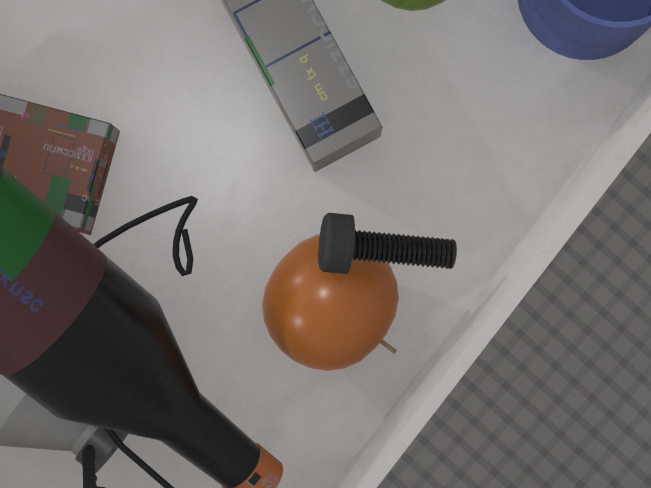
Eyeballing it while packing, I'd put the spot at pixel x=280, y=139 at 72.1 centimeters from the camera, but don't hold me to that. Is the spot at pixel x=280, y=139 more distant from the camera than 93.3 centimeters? no
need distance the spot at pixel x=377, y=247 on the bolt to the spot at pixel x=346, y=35 about 15.5 centimeters
